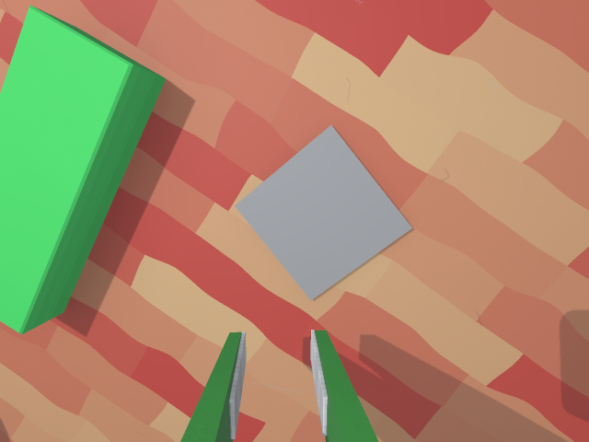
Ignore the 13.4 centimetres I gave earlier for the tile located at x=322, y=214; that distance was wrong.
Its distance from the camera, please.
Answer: 15.6 centimetres.
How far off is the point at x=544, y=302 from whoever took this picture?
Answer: 15 centimetres.
